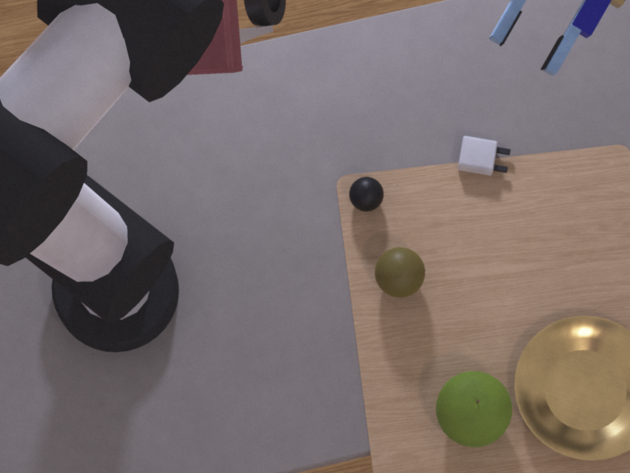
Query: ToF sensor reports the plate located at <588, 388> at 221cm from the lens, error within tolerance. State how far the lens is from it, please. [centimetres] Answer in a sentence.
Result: It's 221cm away.
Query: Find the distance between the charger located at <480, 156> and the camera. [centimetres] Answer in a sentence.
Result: That's 228cm.
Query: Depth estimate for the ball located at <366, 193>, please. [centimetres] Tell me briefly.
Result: 224cm.
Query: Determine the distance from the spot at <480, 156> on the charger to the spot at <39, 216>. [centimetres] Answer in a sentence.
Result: I get 88cm.
